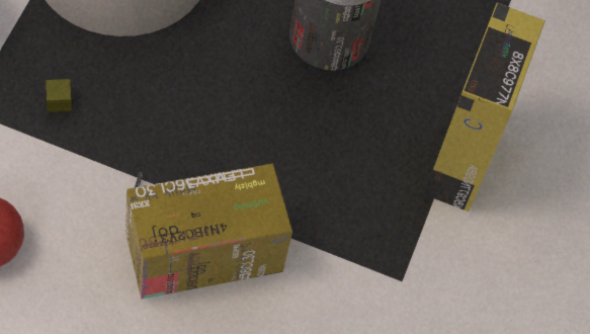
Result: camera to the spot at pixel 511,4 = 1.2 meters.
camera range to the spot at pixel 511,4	1.2 meters.
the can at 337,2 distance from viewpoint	1.1 meters.
